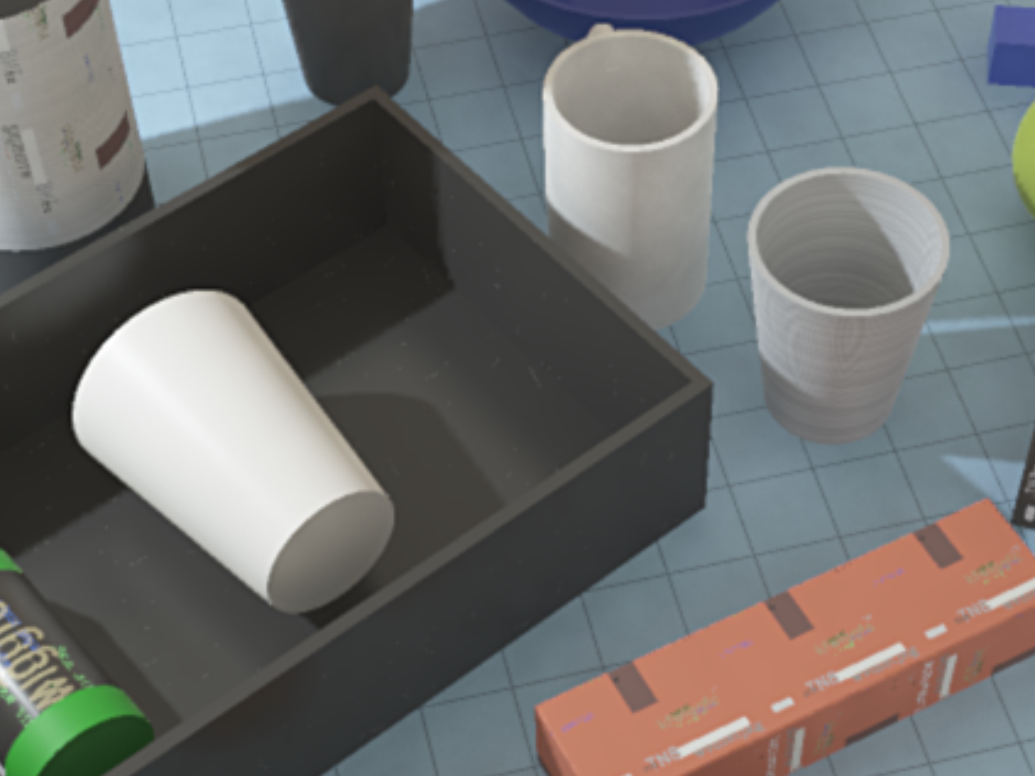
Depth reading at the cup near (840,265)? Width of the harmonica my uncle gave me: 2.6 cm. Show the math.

Physical size ≈ 6.4 cm
Endpoints: (754, 305), (931, 305)
Size in the image = 931 − 754 = 177 px
Focal length ≈ 2250 px
Depth = focal length × physical size ÷ size in the image = 2250 × 6.4 ÷ 177 = 81.4 cm
